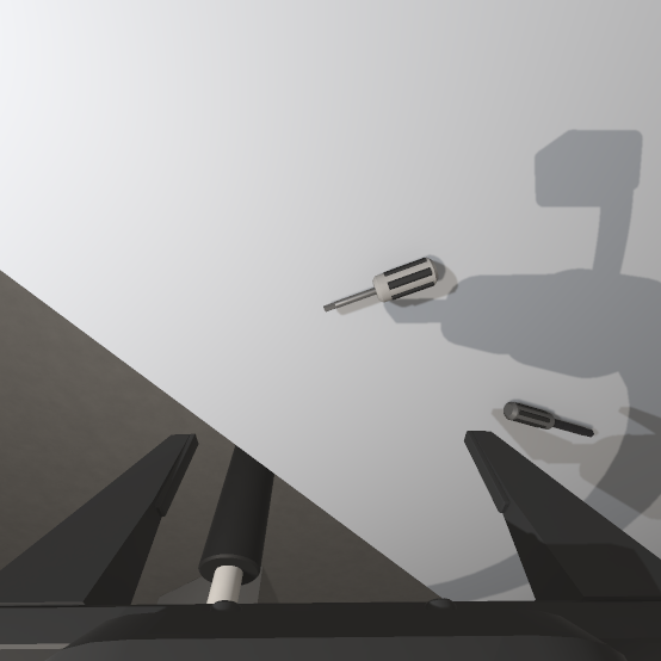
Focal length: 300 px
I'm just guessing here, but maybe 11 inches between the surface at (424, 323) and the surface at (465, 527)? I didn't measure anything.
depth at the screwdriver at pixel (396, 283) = 9 inches
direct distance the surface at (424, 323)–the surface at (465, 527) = 14 inches
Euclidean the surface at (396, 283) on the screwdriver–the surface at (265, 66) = 6 inches
